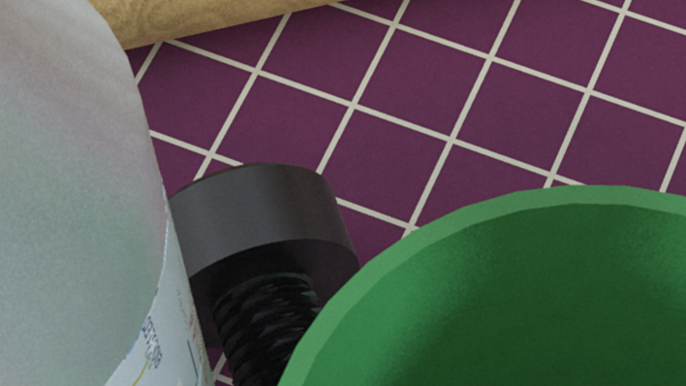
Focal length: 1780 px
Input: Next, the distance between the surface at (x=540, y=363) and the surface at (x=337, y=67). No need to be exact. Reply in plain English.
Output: From the surface at (x=540, y=363) to the surface at (x=337, y=67) it is 0.11m.
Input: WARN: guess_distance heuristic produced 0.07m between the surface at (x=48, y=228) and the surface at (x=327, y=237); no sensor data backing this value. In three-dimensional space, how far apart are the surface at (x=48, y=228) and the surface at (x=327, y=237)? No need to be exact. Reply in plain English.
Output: The vector from the surface at (x=48, y=228) to the surface at (x=327, y=237) has a length of 0.13m.
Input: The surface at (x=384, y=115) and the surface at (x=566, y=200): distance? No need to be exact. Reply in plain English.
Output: A straight line from the surface at (x=384, y=115) to the surface at (x=566, y=200) would be 0.13m long.
